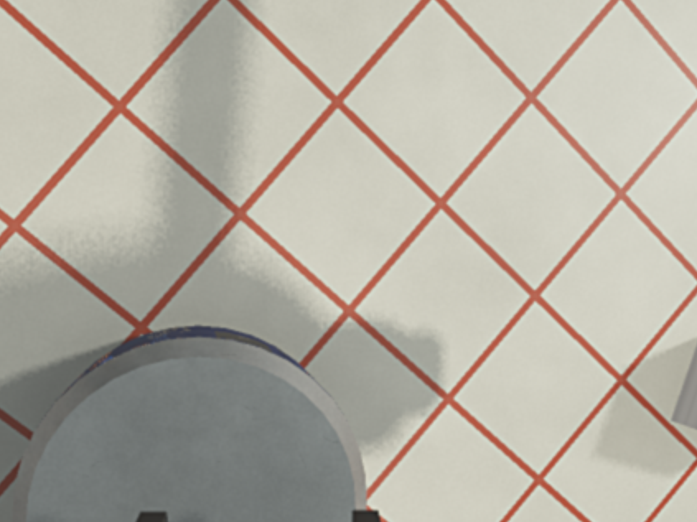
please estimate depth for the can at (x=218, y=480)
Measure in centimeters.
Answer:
15 cm
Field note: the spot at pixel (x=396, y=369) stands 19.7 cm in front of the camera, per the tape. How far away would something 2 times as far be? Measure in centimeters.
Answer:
39.4 cm
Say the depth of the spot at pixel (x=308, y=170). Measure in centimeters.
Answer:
19 cm
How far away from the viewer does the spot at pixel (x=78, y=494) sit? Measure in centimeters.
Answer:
14.3 cm
